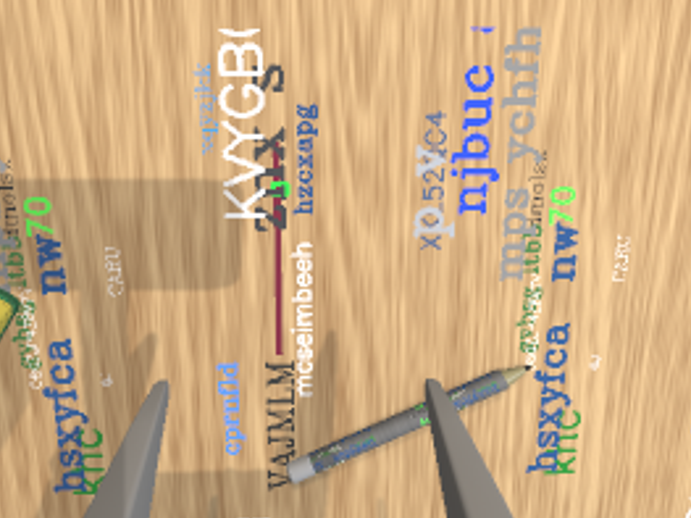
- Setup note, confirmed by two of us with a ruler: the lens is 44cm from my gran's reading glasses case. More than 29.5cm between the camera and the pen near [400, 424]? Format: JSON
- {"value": false}
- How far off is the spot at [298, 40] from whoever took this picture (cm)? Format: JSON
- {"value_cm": 20}
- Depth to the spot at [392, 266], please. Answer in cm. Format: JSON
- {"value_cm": 22.9}
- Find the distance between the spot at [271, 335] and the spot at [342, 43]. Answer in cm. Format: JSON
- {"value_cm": 11.4}
